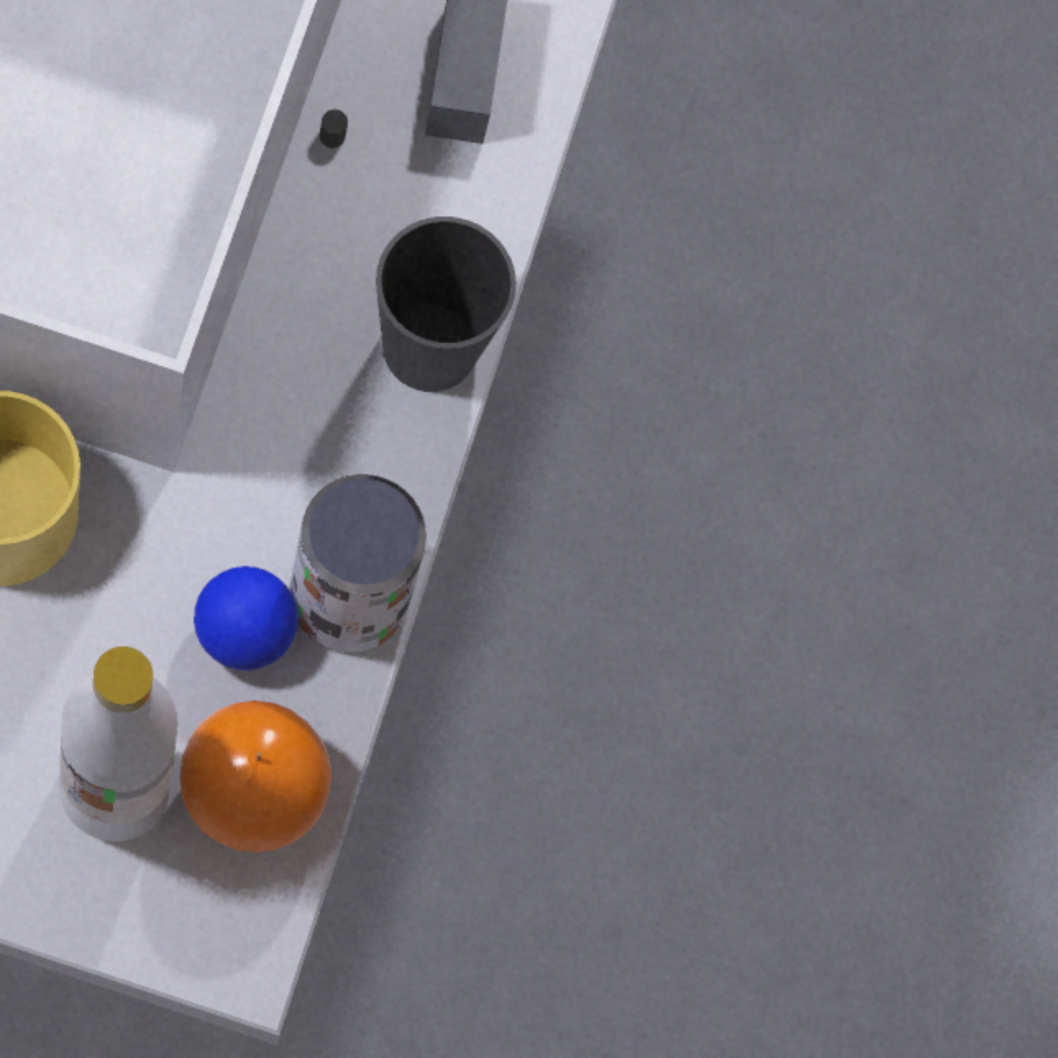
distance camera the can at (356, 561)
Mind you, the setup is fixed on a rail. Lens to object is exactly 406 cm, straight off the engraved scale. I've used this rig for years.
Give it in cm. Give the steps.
Distance from the camera = 406.0 cm, as given
There's nothing to calculate: the depth is 406.0 cm.
